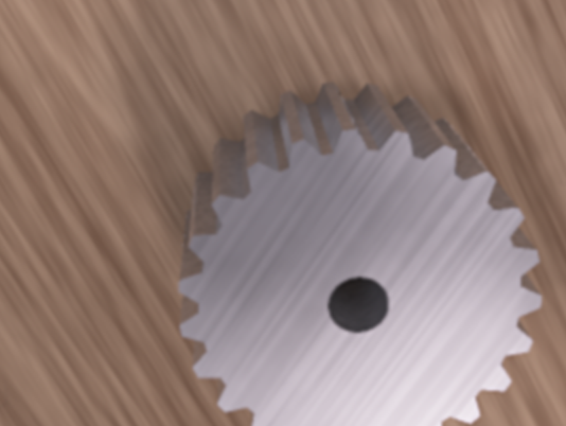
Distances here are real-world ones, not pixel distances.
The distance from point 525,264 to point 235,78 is 4 cm.
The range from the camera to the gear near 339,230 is 11.1 cm.
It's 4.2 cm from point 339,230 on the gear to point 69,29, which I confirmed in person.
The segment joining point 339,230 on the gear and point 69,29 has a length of 4.2 cm.
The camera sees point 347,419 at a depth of 11.9 cm.
